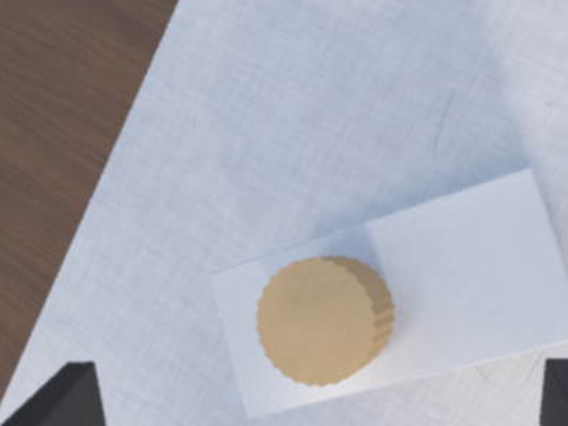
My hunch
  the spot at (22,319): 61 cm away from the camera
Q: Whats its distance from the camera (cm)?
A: 116.9
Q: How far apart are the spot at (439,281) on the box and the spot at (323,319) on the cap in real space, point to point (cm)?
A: 3.6
